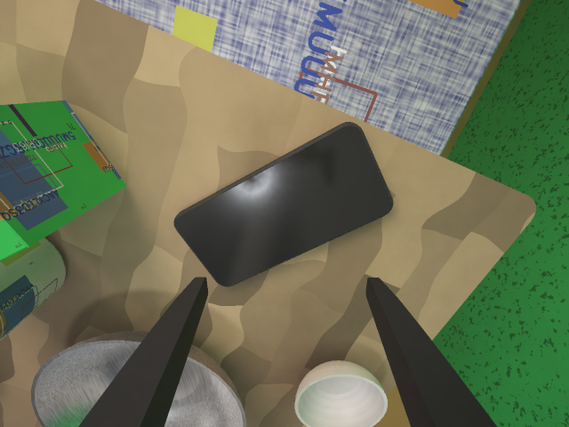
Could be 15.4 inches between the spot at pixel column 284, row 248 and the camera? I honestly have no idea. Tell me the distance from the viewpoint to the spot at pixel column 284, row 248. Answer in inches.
9.5 inches

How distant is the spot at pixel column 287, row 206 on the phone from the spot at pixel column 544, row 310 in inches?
18.9 inches

